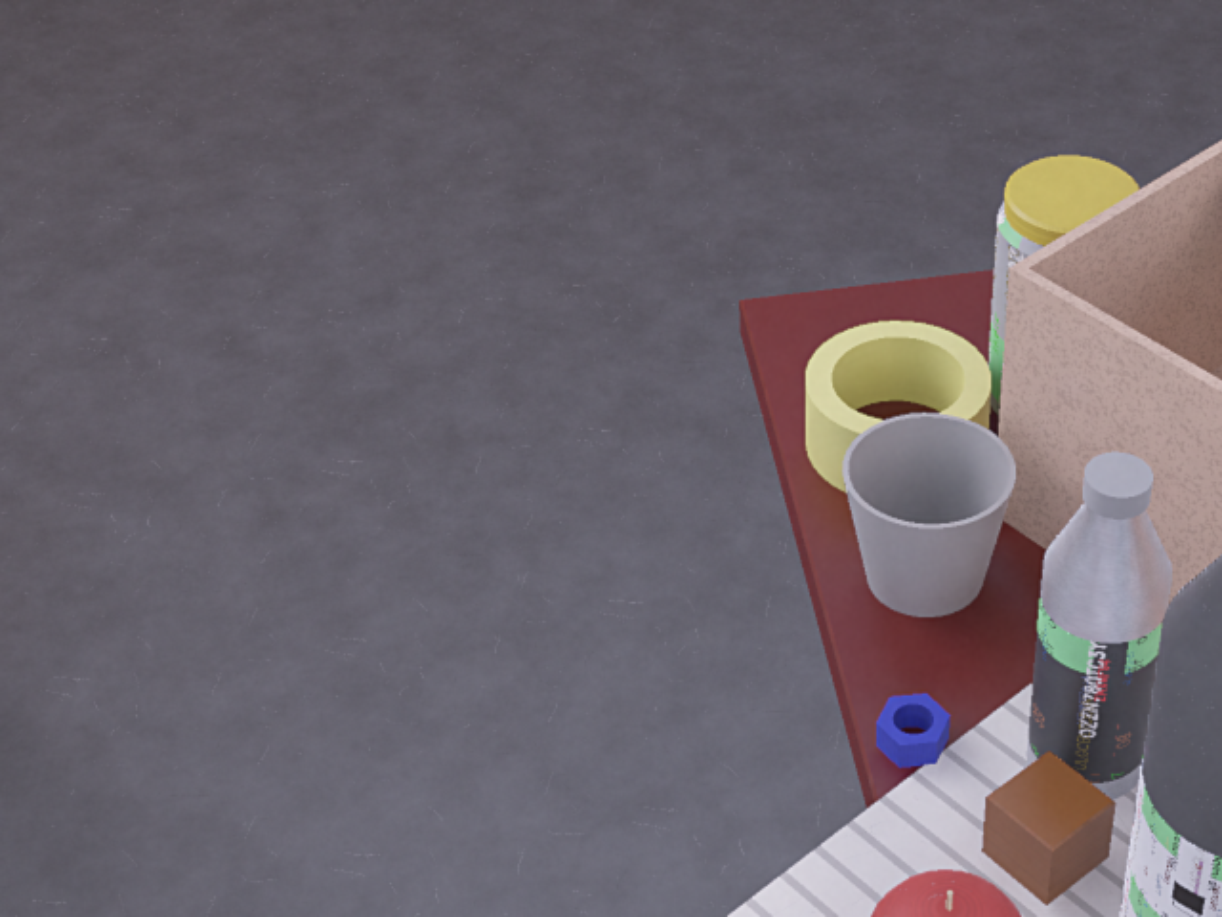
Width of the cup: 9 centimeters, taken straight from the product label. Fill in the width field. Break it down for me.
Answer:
True span ≈ 9.0 cm (your figure)
Answer: 9.0 cm
